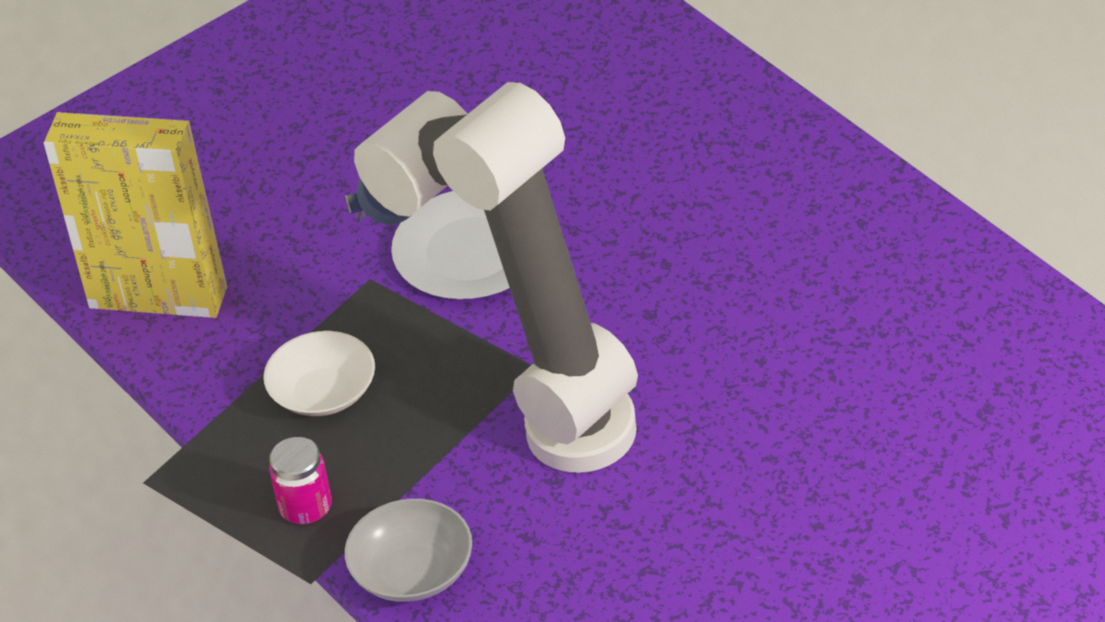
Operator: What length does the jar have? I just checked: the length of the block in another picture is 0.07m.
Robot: 0.1m
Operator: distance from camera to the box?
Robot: 3.99m
